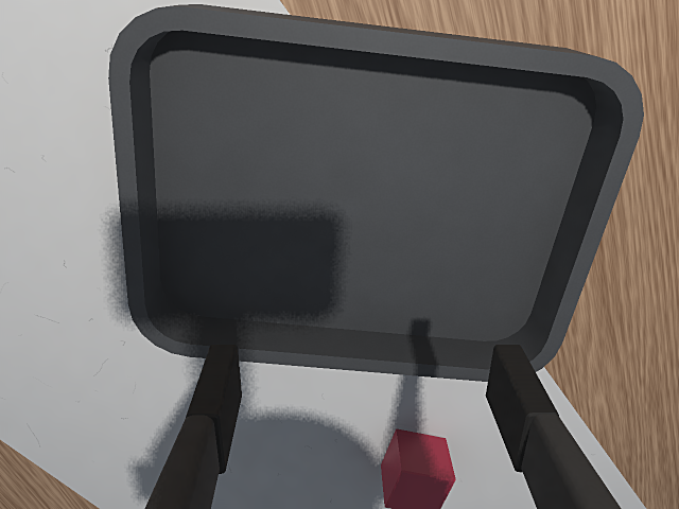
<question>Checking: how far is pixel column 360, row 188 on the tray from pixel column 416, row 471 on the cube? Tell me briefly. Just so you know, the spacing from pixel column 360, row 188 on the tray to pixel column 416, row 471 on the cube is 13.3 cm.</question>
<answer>Straight line: 13.3 cm.</answer>
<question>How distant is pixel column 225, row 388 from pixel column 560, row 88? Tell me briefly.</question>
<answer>I get 15.1 cm.</answer>
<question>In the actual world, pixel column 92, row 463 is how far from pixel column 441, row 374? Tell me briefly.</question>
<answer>Straight line: 18.8 cm.</answer>
